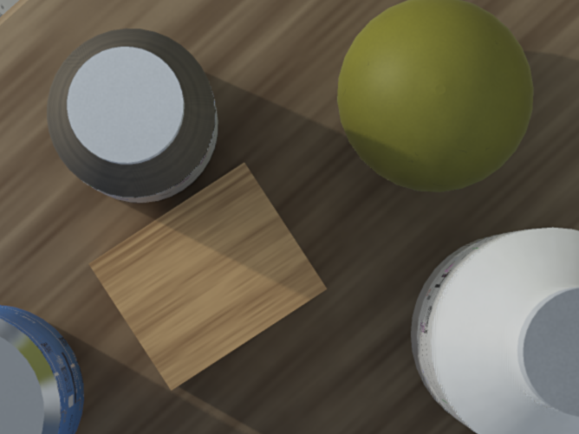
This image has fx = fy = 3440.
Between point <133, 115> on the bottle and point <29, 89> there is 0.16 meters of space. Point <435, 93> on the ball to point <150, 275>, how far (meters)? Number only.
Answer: 0.108
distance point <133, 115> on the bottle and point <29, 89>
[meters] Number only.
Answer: 0.16
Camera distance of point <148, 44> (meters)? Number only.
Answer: 1.035
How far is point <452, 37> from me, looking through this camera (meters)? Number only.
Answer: 1.098
